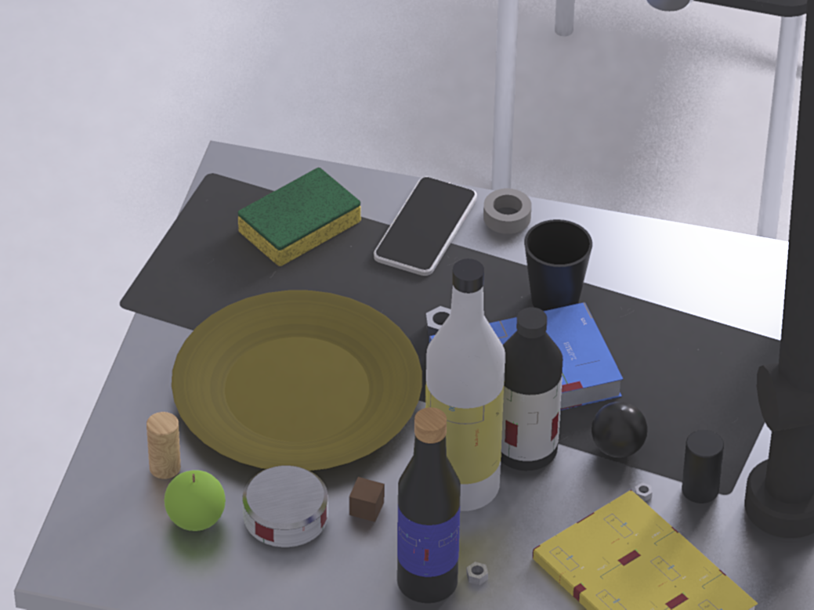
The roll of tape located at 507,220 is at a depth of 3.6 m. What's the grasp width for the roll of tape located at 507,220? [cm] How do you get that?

Depth: about 360.0 cm (given)
Edge pixels: (483, 211), (530, 211)
Apparent size = 530 - 483 = 47 px
Focal length: about 3360 px
Actual size = depth * apparent size / focal length = 360.0 * 47 / 3360 = 5.0 cm
